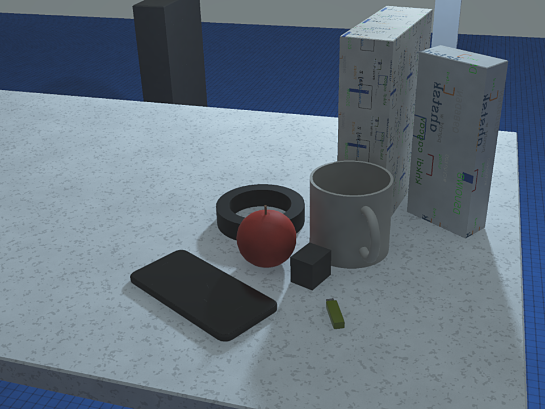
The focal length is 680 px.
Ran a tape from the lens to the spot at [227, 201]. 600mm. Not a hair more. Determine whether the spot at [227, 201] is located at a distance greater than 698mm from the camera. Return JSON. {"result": false}
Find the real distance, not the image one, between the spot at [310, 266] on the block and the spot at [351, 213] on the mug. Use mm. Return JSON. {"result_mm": 50}
